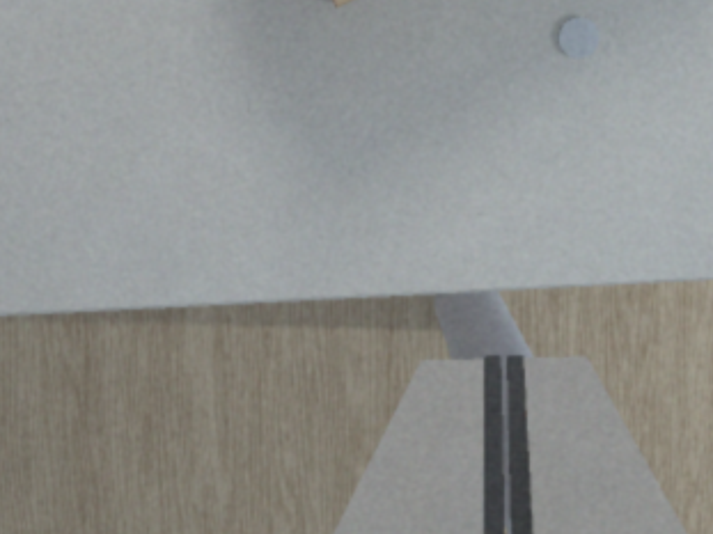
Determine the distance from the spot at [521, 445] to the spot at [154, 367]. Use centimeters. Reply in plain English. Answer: The distance is about 133.8 centimeters.
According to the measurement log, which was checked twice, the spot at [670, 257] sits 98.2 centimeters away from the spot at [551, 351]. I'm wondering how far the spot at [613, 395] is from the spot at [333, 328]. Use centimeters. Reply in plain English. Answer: I get 42 centimeters.
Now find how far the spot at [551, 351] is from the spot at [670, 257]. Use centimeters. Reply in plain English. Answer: You said it's 98.2 centimeters.
